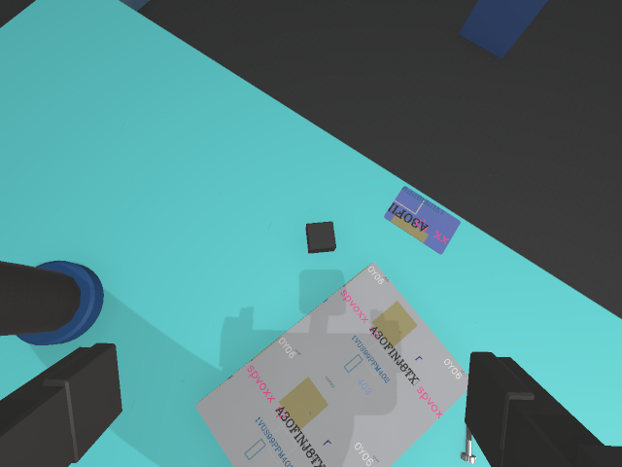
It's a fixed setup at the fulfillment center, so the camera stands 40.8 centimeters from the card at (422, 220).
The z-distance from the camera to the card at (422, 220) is 40.8 centimeters.
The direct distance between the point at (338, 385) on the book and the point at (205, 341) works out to 15.4 centimeters.
